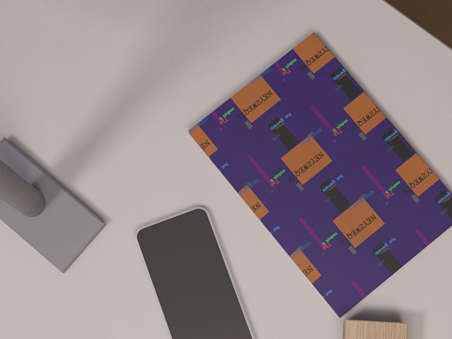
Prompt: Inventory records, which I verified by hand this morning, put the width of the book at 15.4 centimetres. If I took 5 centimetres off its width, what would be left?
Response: Going by the figure you gave, it's 10.4 centimetres.

